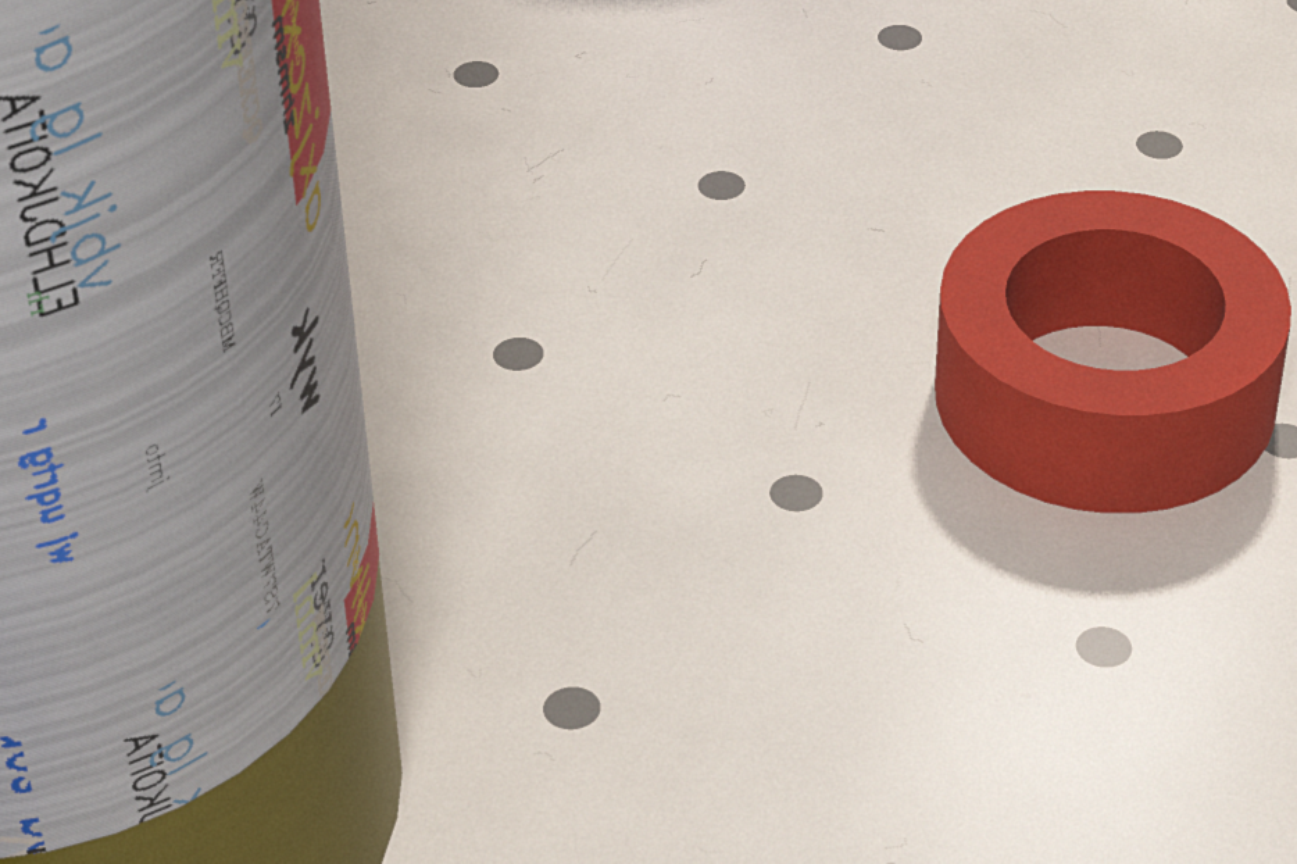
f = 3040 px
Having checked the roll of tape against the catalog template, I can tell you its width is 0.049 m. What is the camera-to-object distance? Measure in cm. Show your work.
True size = 4.9 cm (given)
Opposite edges: (938, 332), (1281, 371)
Apparent size = √((1281 - 938)² + (371 - 332)²) = 345 px
Depth = focal length · true size / apparent size = 3040 · 4.9 / 345 = 43.2 cm
